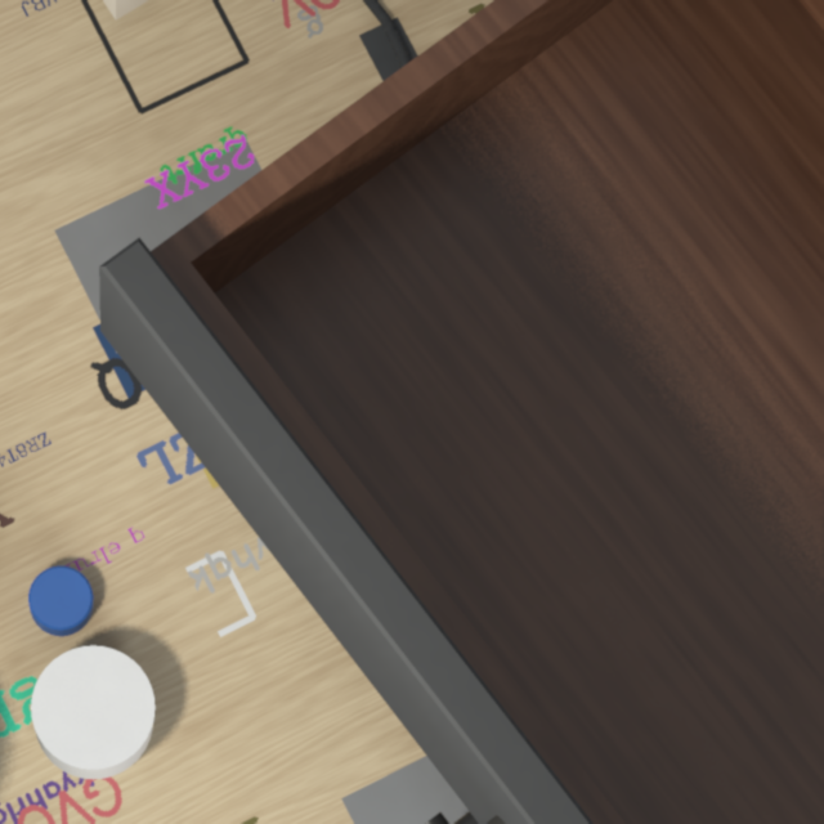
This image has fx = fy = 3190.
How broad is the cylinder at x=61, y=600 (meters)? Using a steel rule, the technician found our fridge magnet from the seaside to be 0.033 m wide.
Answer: 0.023 m
